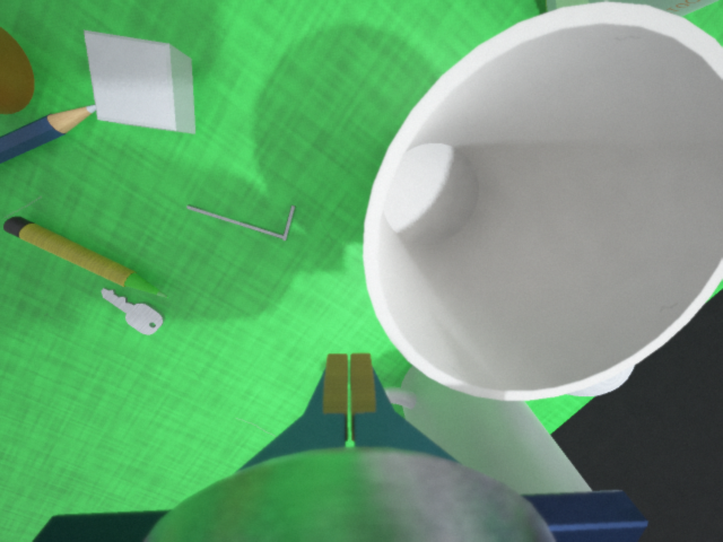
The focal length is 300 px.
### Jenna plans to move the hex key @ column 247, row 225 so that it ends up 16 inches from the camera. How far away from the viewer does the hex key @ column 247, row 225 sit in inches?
Along the camera's viewing axis, the hex key @ column 247, row 225 is 6.6 inches out.

